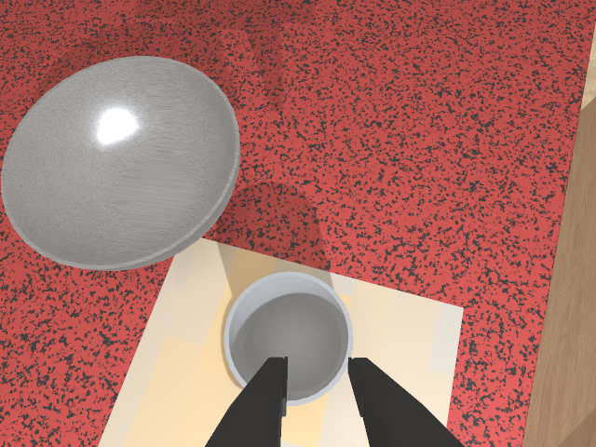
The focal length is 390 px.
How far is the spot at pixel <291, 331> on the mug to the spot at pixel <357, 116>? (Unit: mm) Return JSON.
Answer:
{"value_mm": 224}
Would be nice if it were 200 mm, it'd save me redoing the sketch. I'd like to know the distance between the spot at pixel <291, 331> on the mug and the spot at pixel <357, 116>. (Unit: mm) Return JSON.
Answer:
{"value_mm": 224}
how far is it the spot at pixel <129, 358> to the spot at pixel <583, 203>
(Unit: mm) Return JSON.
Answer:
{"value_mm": 1246}
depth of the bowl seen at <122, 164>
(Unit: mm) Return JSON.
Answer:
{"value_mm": 387}
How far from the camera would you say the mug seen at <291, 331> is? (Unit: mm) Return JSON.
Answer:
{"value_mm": 325}
